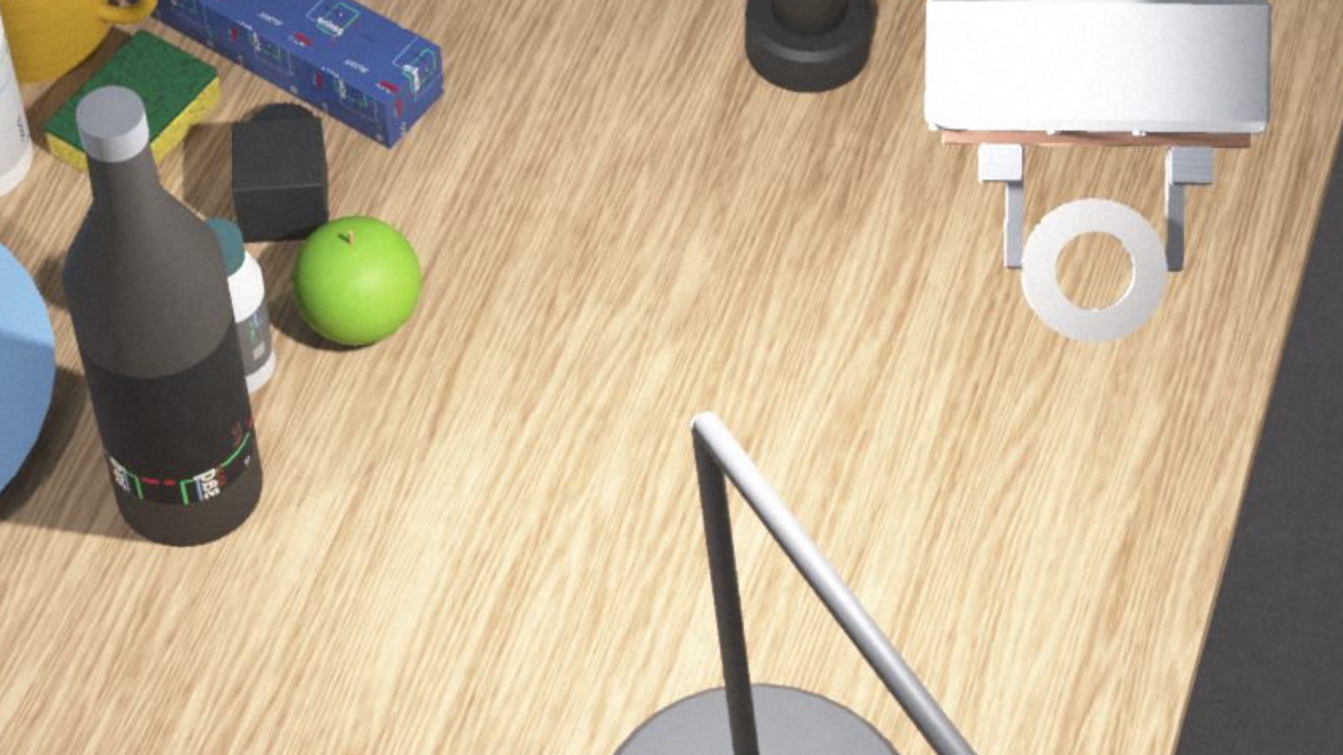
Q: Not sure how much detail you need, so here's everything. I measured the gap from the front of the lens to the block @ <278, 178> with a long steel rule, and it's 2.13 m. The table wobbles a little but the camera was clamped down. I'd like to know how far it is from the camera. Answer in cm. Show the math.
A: Depth = 213.0 cm (your figure)
No estimate is needed, so the answer is 213.0 cm.
